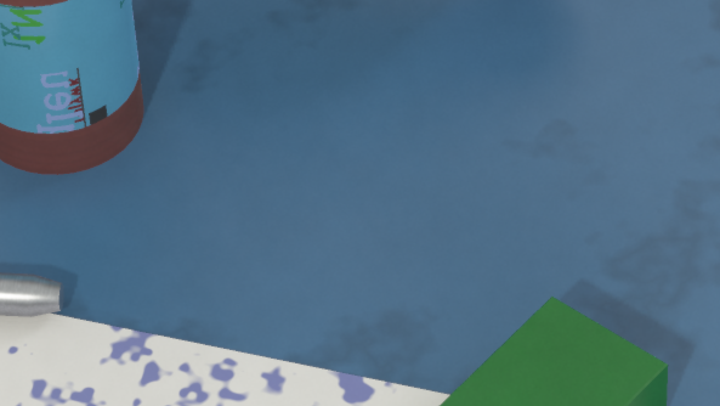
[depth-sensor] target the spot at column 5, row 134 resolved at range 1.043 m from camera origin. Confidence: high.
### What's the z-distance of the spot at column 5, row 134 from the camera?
It's 1.043 m, as stated.

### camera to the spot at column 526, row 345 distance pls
The camera is 0.972 m from the spot at column 526, row 345.

